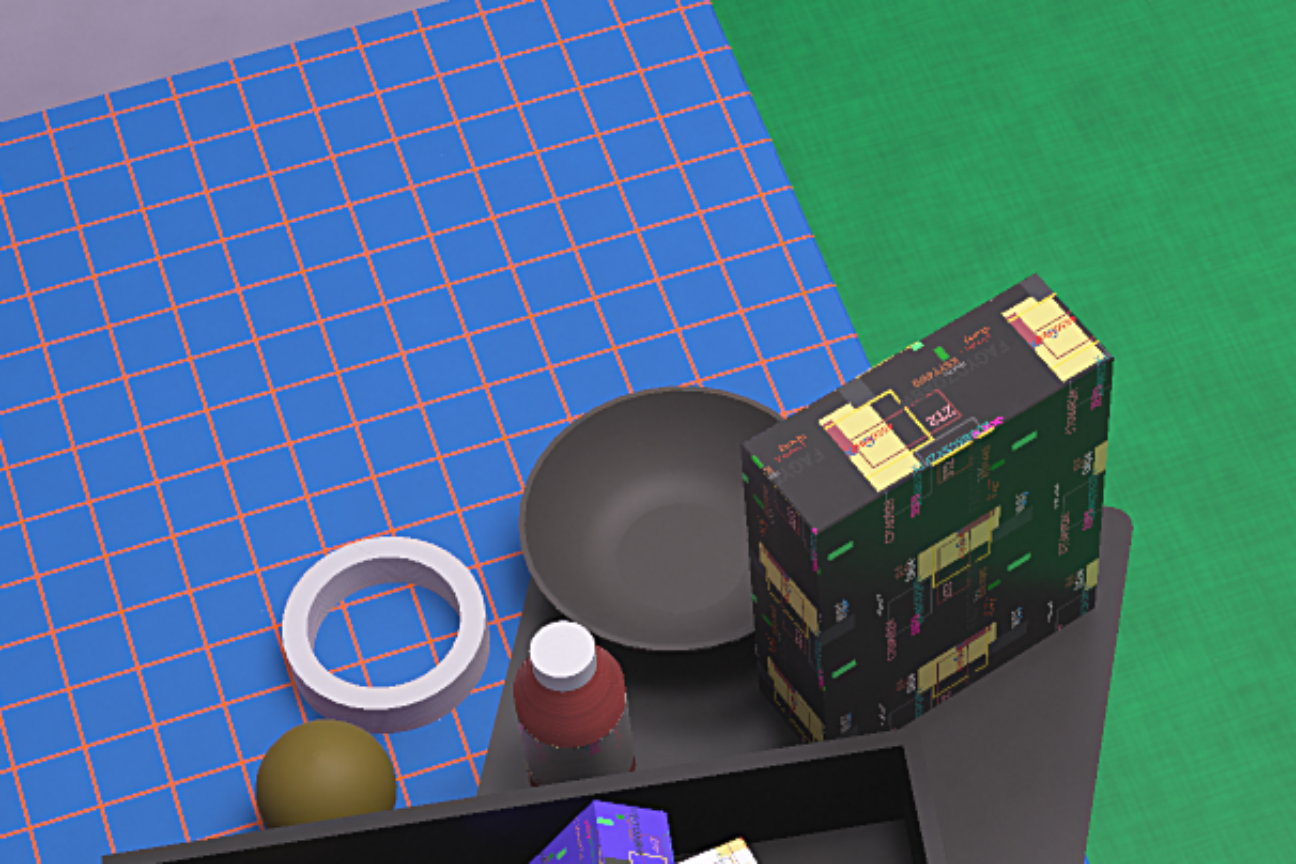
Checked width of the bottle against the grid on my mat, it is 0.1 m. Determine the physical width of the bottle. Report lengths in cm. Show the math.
True size ≈ 10.0 cm (as stated)
So the width is 10.0 cm.
